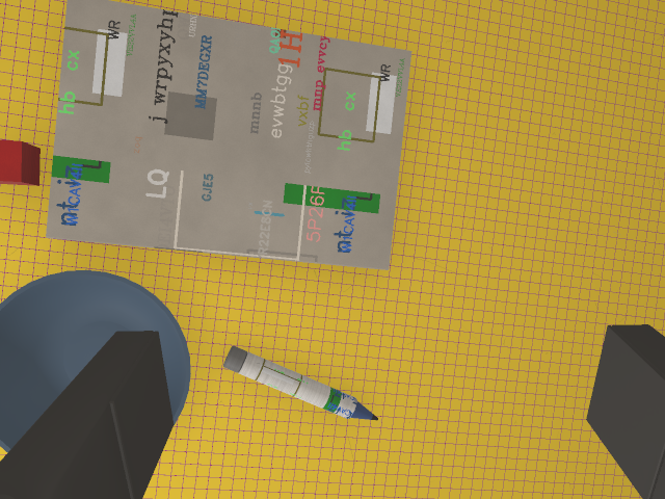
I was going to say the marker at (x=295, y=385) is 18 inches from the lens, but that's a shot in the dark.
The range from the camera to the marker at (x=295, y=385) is 14.1 inches.
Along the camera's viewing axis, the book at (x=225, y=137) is 13.4 inches out.
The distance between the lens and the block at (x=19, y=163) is 12.4 inches.
